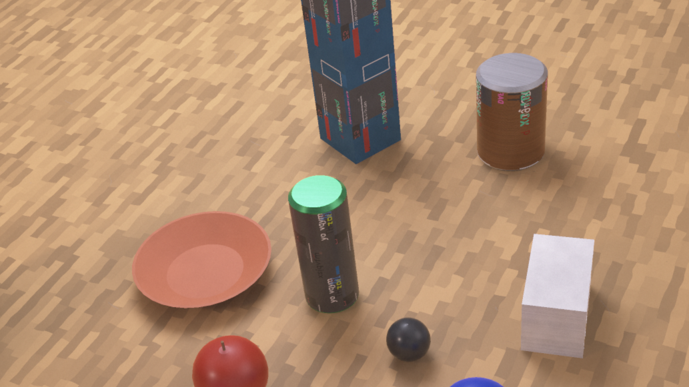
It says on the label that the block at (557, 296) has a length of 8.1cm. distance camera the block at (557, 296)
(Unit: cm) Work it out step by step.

True size ≈ 8.1 cm (given)
Edges: (550, 353), (562, 236)
Size in the image = √((562 - 550)² + (353 - 236)²) = 118 px
Focal length ≈ 980 px
Distance = focal length × true size / size in the image = 980 × 8.1 / 118 = 67.3 cm
